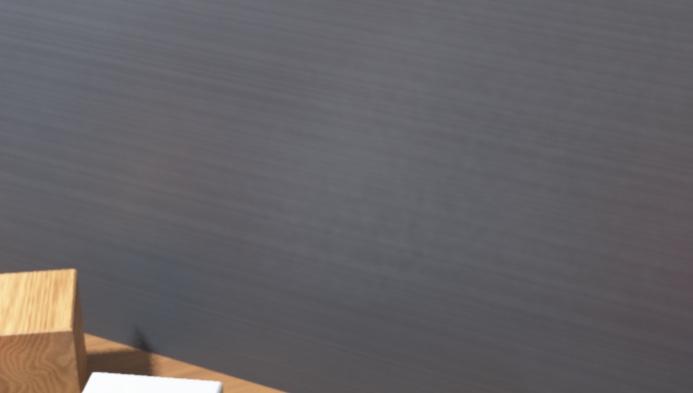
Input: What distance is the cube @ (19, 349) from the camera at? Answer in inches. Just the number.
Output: 21.4
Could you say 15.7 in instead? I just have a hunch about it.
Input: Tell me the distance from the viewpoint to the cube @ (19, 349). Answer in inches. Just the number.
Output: 21.4
